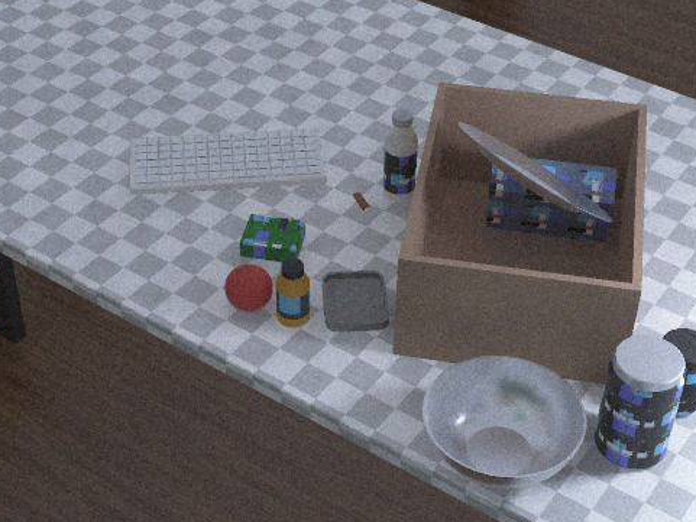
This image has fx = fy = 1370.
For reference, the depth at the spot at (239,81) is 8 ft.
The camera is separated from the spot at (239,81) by 8 ft.
